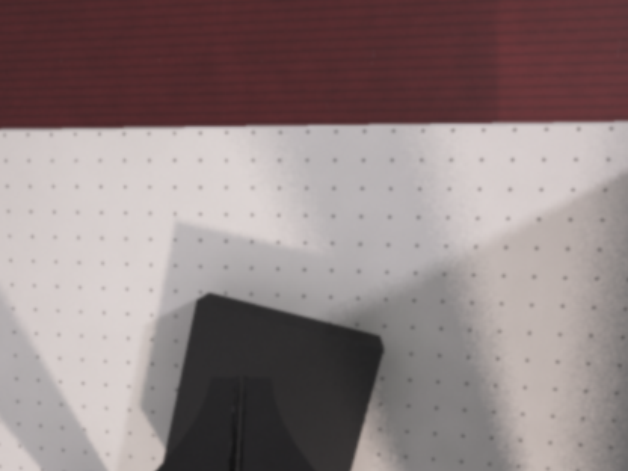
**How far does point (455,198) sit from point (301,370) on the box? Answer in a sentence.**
The 3D distance between point (301,370) on the box and point (455,198) comes to 0.165 m.

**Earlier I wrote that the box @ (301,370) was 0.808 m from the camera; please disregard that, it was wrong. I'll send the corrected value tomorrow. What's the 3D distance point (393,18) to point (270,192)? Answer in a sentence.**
Point (393,18) and point (270,192) are 0.726 m apart.

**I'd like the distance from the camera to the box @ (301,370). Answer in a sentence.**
The z-distance from the camera to the box @ (301,370) is 0.358 m.

